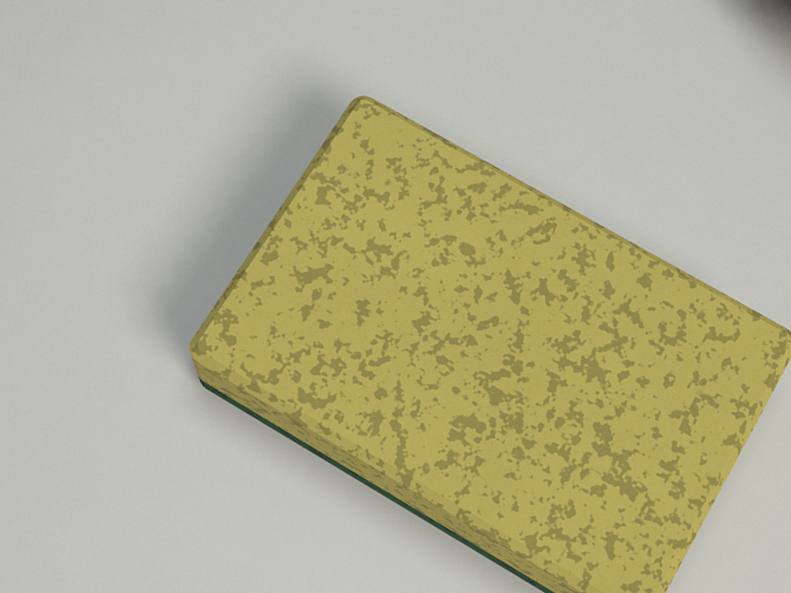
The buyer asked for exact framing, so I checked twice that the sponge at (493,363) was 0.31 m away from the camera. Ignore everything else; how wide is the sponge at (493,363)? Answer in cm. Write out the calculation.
Depth = 31.0 cm (given)
Endpoints: (405, 508), (571, 208)
Span in pixels = √((571 − 405)² + (508 − 208)²) = 343 px
Focal length ≈ 1370 px
Actual span = depth × span in pixels ÷ focal length = 31.0 × 343 ÷ 1370 = 7.8 cm
